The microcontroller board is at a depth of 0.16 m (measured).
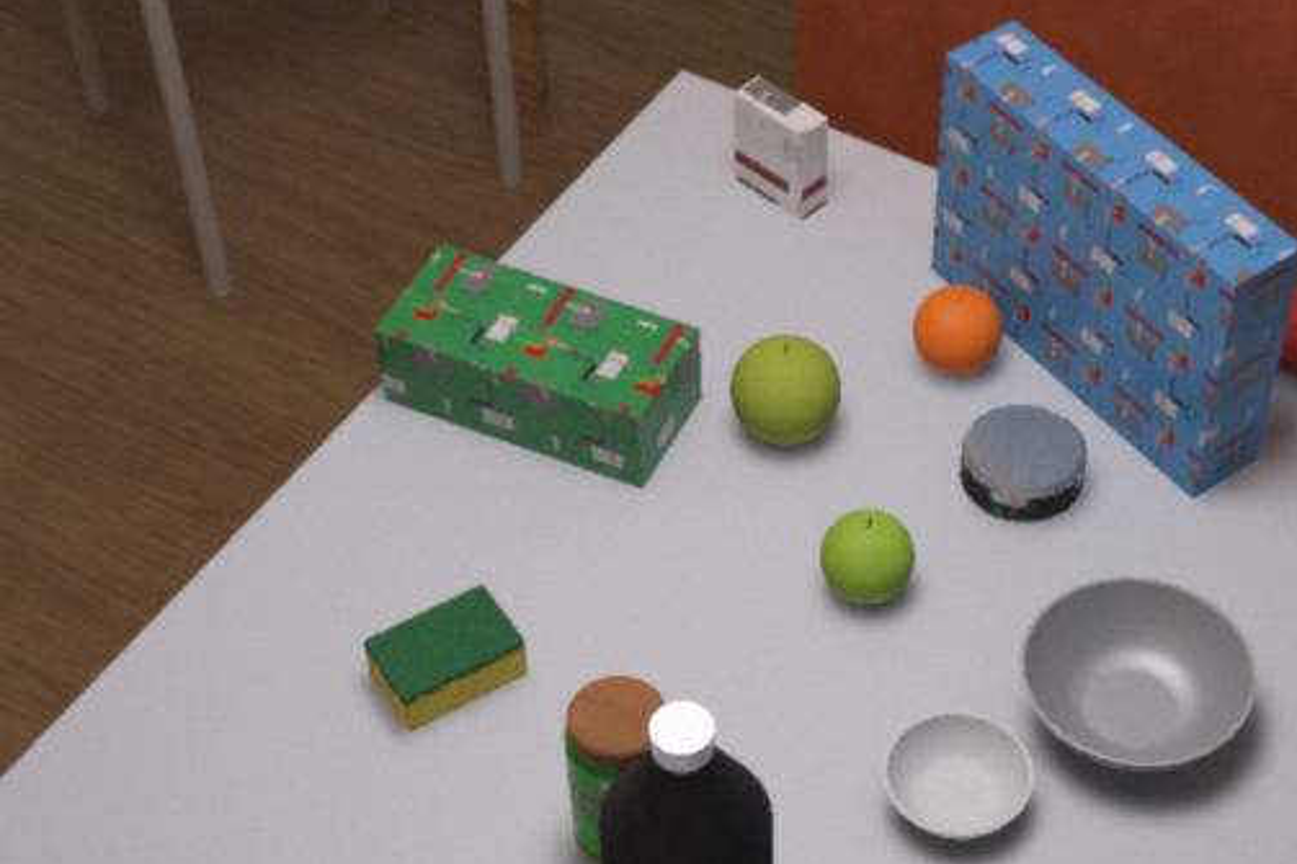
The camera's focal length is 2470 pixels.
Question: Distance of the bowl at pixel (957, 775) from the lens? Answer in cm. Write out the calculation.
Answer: Physical size ≈ 9.2 cm
Endpoints: (883, 775), (1032, 775)
Size in the image = 1032 − 883 = 149 px
Depth = focal length × physical size / size in the image = 2470 × 9.2 / 149 = 152.5 cm
